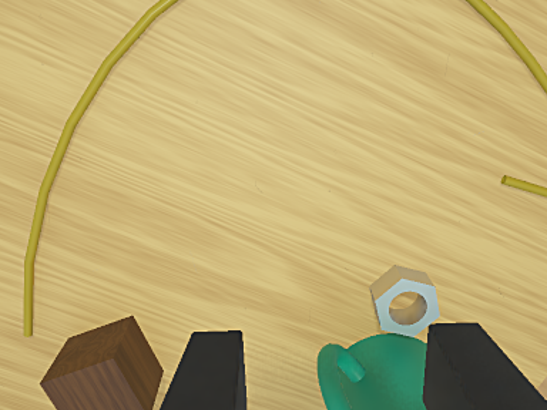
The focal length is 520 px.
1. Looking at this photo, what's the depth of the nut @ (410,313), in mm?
284
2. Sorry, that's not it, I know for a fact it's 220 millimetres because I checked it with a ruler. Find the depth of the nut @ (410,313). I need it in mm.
220
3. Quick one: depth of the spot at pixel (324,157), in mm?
203
